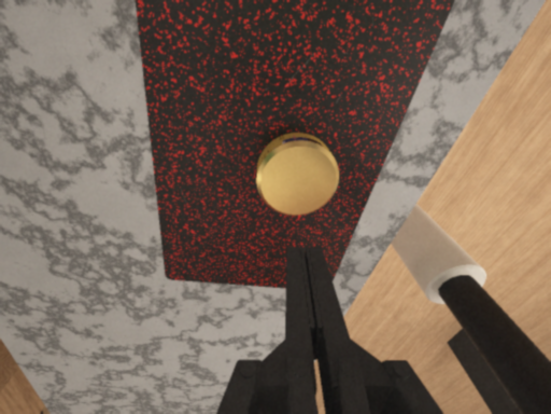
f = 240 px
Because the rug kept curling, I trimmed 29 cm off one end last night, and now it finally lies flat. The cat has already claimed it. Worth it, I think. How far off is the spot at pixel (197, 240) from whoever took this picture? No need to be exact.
Approx. 32 cm
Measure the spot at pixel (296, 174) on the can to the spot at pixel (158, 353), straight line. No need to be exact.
Approx. 47 cm
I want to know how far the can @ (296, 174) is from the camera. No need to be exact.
Approx. 24 cm
